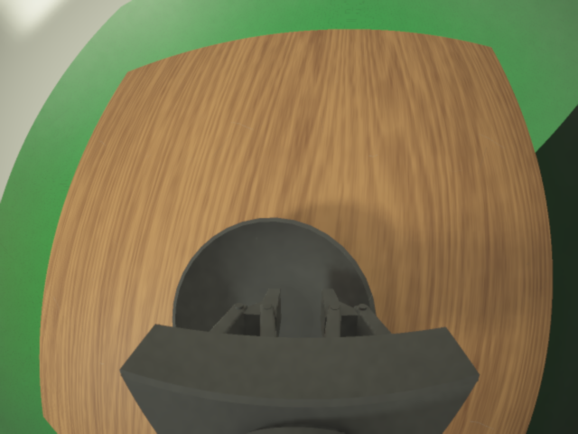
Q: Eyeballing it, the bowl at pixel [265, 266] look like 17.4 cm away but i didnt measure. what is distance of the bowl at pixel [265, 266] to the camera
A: 20.6 cm
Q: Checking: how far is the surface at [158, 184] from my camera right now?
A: 27.2 cm
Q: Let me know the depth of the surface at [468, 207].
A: 18.8 cm
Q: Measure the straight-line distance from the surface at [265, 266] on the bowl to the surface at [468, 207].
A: 18.4 cm
